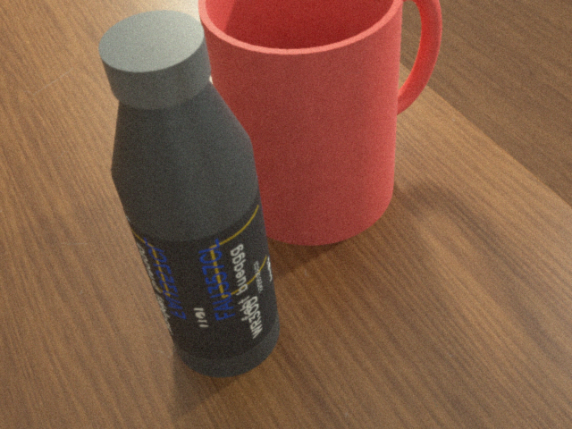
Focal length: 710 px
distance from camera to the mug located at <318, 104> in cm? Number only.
27.5
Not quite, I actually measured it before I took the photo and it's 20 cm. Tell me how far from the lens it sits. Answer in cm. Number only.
20
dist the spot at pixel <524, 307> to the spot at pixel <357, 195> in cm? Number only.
6.4
